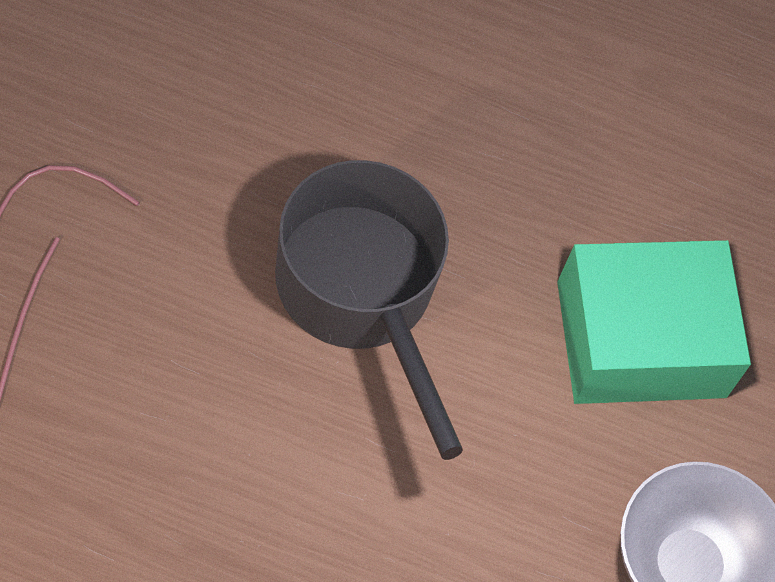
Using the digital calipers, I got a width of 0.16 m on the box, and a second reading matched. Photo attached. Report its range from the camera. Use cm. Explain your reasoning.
Actual span ≈ 16.0 cm (given)
Edge pixels: (563, 324), (742, 317)
Span in pixels = √((742 - 563)² + (324 - 317)²) = 179 px
Focal length ≈ 1980 px
Distance = focal length × actual span / span in pixels = 1980 × 16.0 / 179 = 177.0 cm
